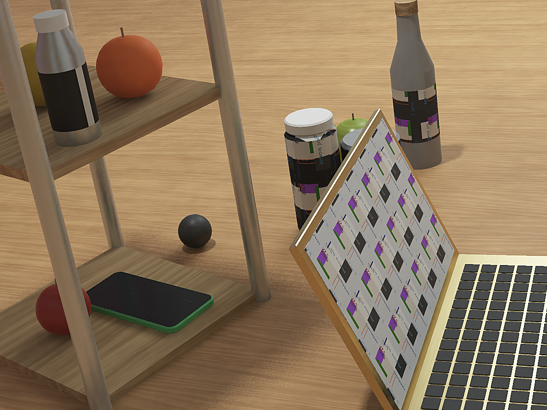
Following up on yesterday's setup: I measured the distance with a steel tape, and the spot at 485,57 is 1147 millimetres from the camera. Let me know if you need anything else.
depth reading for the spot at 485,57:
1147 millimetres
